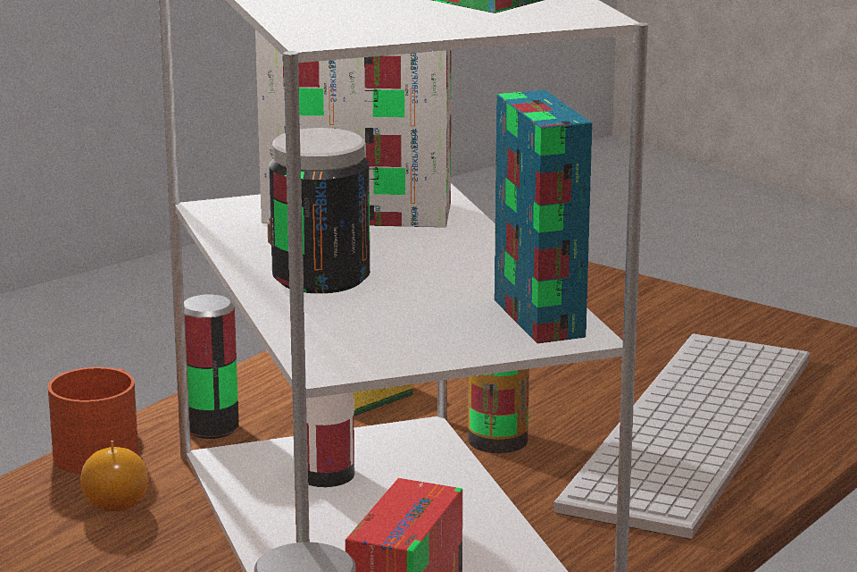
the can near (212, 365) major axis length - 0.14 meters
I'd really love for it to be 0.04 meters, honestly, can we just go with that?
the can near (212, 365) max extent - 0.14 meters
